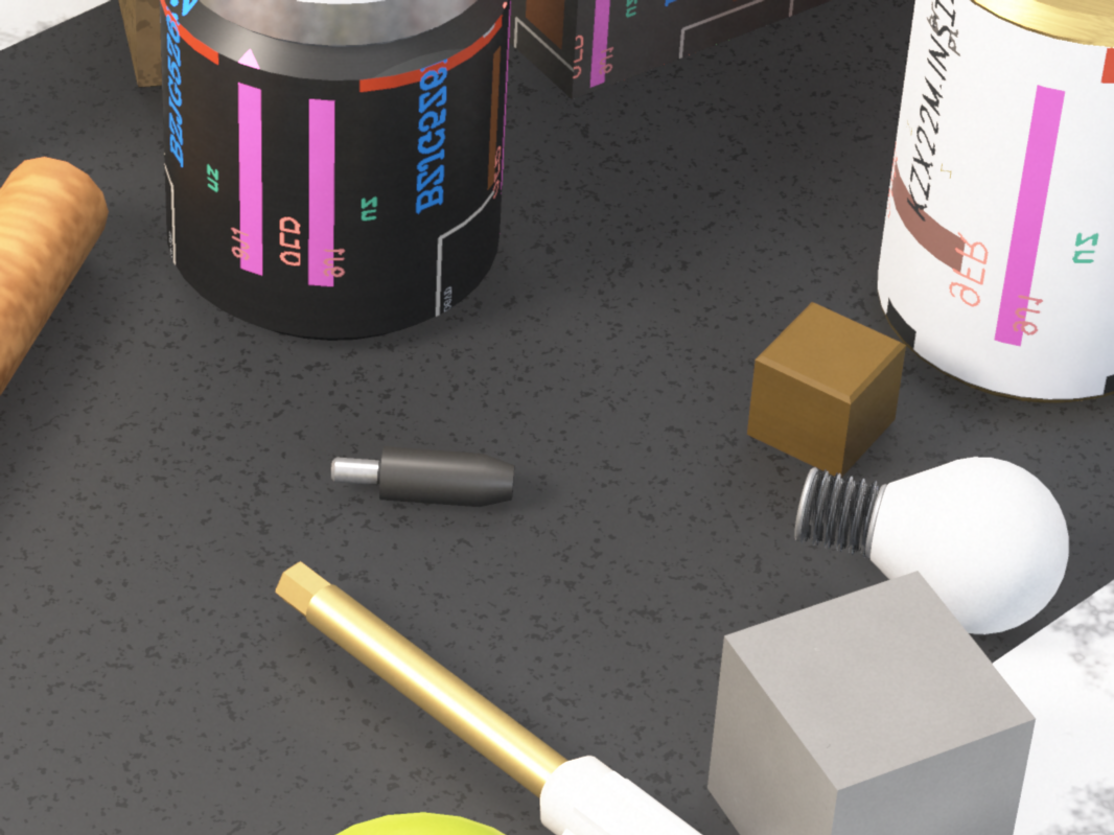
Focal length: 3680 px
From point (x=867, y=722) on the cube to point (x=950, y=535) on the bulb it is 71 mm.
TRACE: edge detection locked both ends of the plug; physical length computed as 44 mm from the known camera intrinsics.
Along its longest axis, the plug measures 44 mm.
